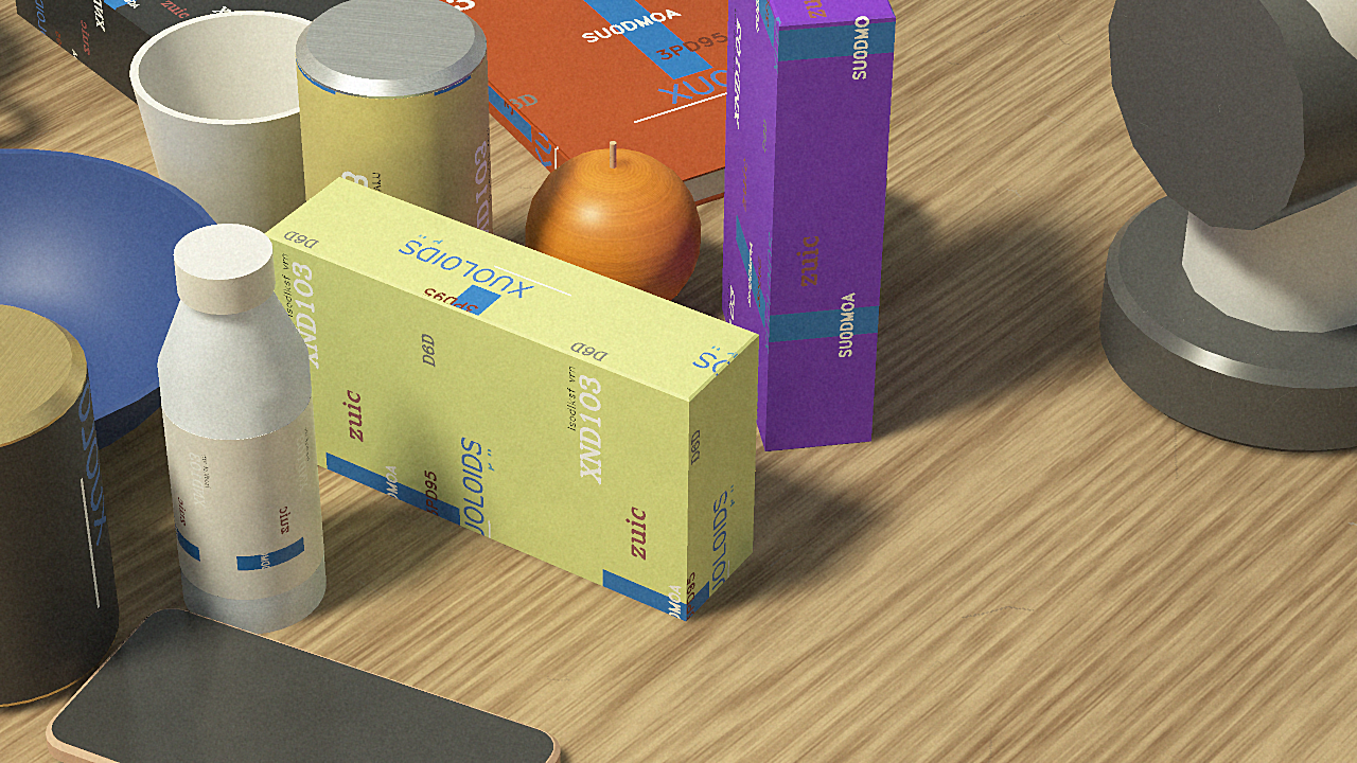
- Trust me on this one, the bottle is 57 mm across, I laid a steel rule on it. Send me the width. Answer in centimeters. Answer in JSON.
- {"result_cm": 5.7}
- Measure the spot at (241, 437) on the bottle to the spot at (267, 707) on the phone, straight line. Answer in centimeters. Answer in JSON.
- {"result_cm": 10.6}
